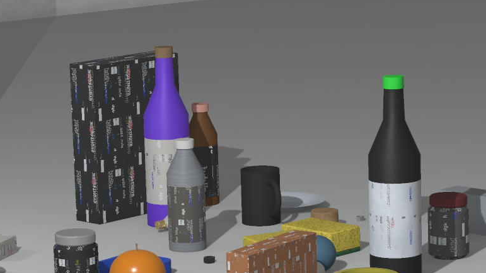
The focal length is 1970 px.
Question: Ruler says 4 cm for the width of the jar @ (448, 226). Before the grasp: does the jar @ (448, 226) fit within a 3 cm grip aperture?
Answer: no

